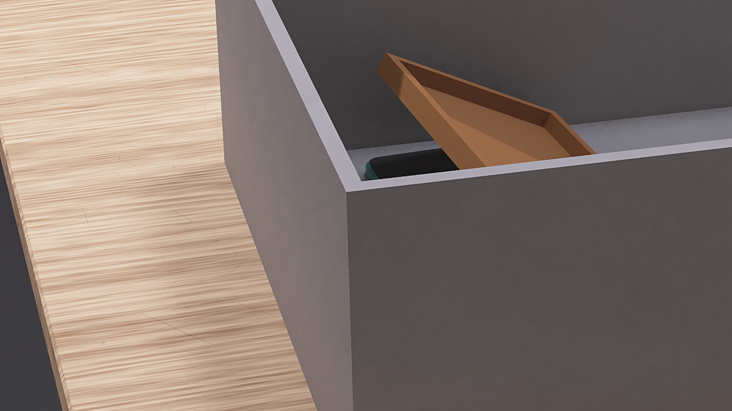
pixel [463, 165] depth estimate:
122.7 centimeters.
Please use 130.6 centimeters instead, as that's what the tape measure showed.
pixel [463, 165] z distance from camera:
130.6 centimeters.
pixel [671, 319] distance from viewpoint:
110.2 centimeters.
